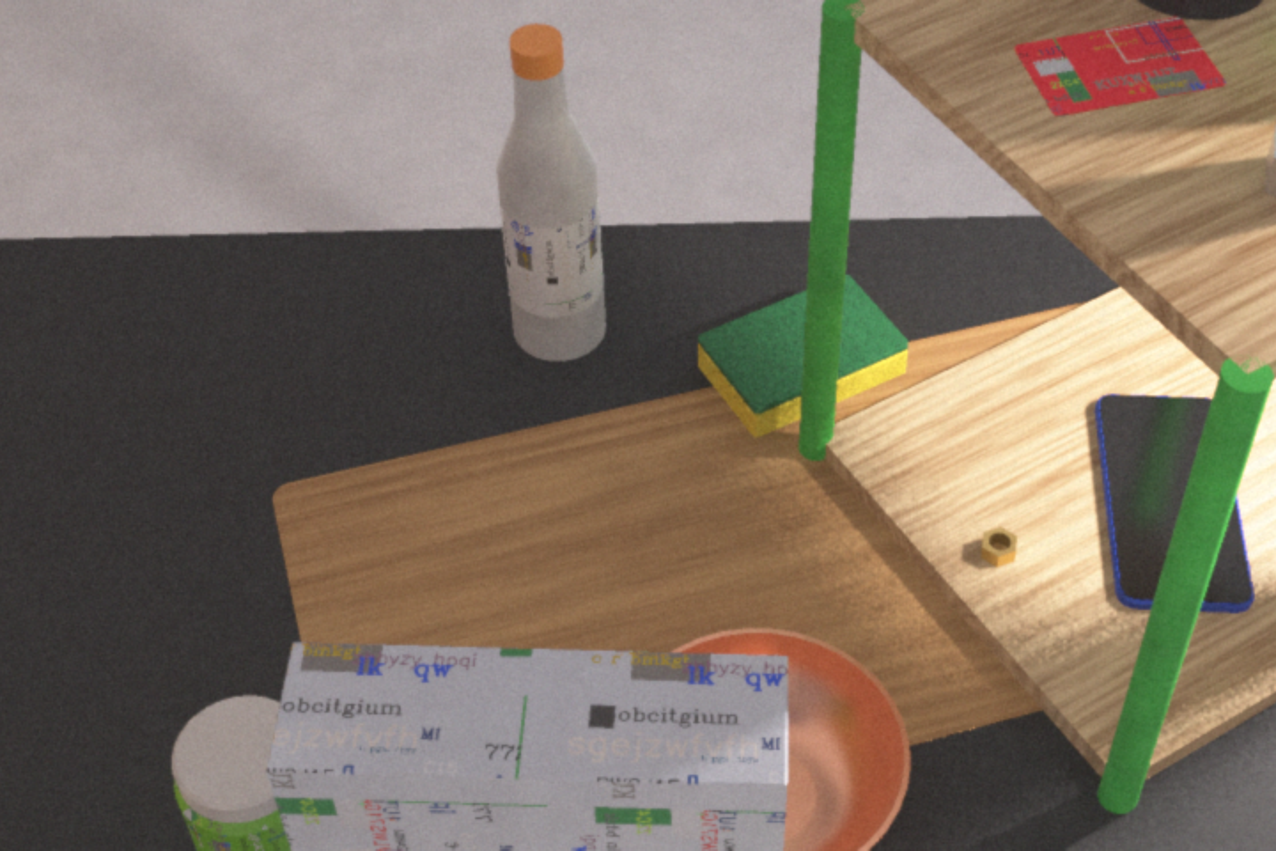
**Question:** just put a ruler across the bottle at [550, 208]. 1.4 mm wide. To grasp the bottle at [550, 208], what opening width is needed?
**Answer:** That 1.4 mm doesn't fit this picture. I'd estimate 57 mm.

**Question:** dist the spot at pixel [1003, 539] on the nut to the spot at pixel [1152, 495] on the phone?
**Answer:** 95 mm

